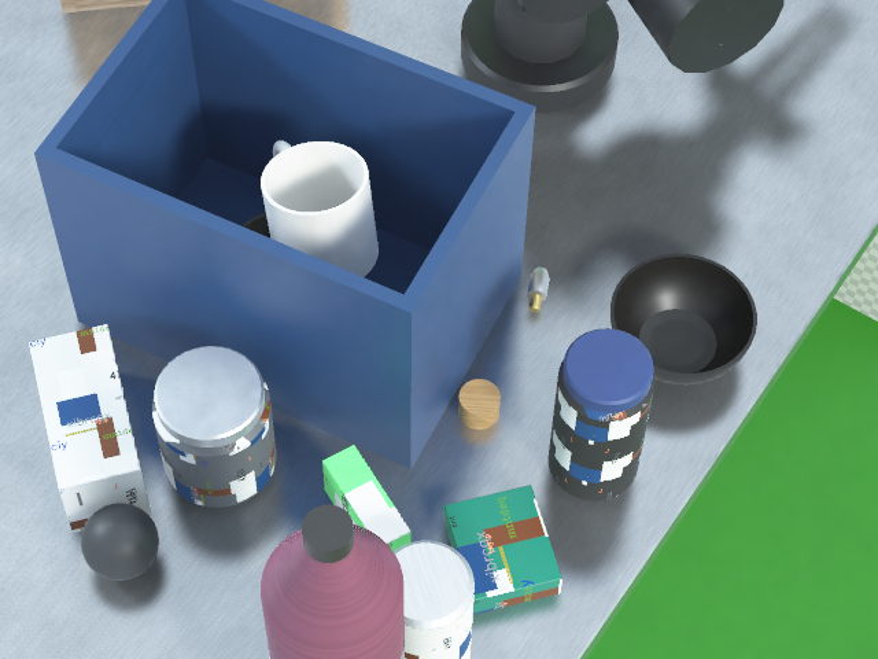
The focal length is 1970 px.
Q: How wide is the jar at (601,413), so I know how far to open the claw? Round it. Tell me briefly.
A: Close to 0.07 meters.
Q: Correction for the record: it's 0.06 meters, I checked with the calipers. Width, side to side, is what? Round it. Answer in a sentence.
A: It's 0.06 meters, as stated.
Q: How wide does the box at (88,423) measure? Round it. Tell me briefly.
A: 0.05 meters wide.
